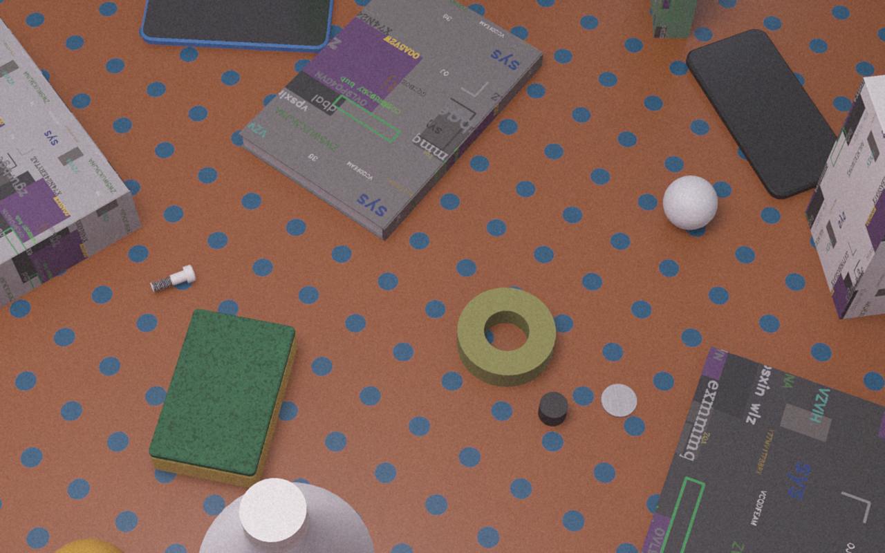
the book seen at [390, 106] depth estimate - 1131 millimetres.
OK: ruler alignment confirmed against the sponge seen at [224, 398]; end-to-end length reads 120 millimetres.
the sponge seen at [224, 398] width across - 79 millimetres.
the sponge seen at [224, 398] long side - 120 millimetres.
